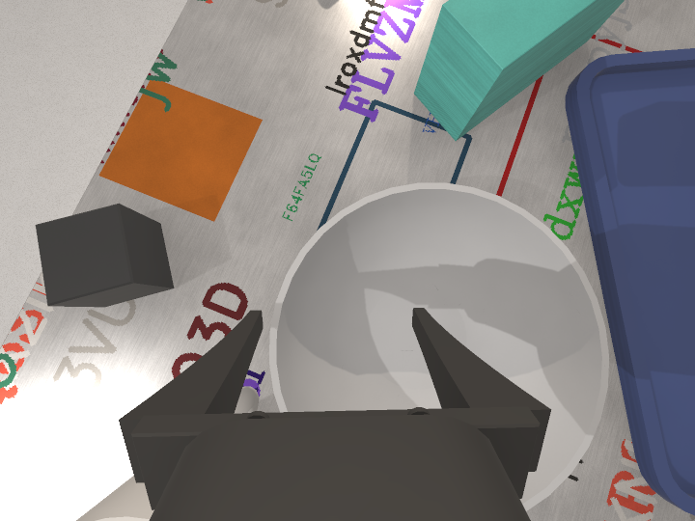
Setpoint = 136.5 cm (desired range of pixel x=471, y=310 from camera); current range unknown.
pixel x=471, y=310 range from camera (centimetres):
19.3
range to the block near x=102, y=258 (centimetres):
16
